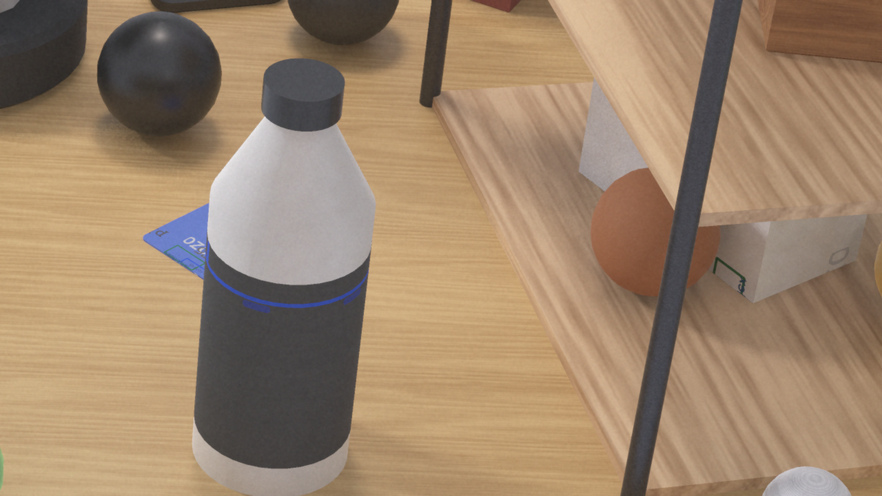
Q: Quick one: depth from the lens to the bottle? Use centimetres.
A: 102
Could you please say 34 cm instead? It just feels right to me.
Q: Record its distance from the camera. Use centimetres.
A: 102
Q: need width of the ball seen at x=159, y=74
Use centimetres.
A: 5.7
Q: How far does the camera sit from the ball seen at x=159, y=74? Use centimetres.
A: 124.2
